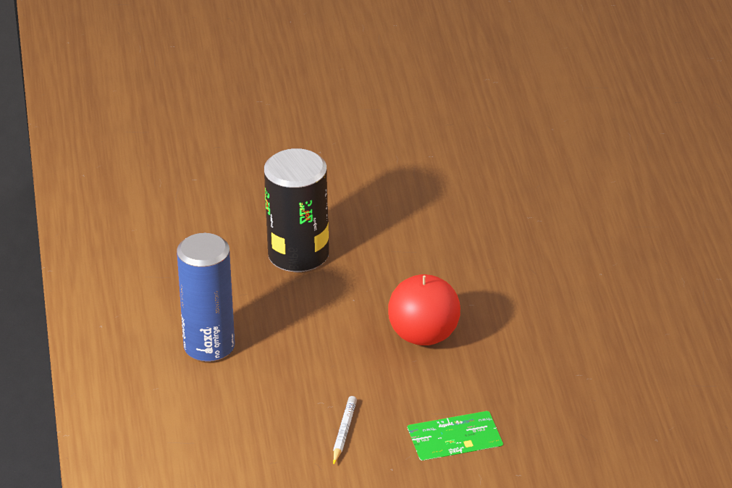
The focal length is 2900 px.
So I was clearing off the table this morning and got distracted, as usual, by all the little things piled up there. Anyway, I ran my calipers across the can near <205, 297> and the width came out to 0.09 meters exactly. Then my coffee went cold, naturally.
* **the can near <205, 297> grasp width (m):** 0.09
